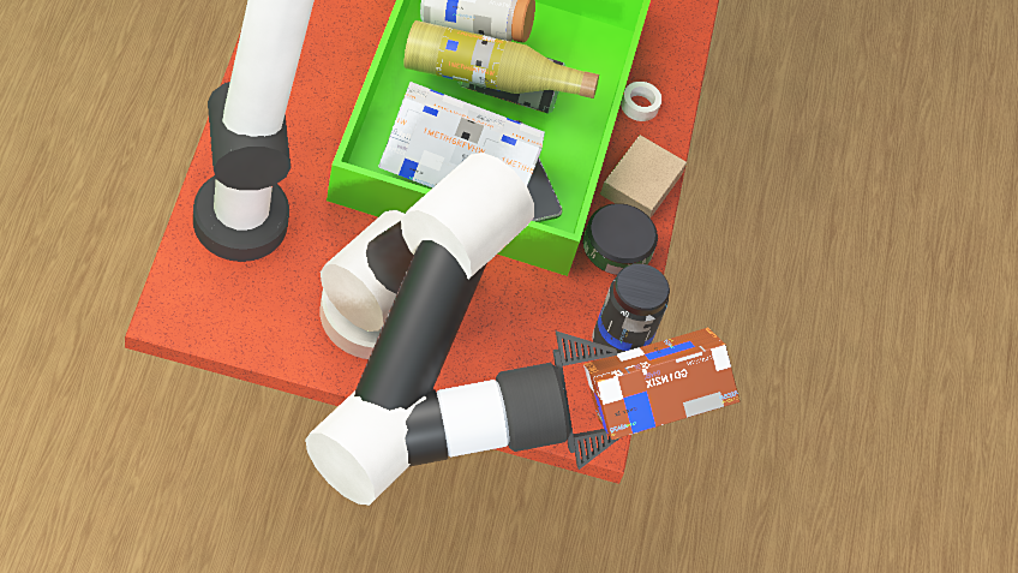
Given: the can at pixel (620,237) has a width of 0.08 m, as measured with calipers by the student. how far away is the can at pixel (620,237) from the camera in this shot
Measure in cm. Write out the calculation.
True span = 8.0 cm (given)
Opposite edges: (589, 223), (652, 255)
Apparent span = √((652 − 589)² + (255 − 223)²) = 71 px
Focal length ≈ 2070 px
Distance = focal length × true span / apparent span = 2070 × 8.0 / 71 = 233.2 cm
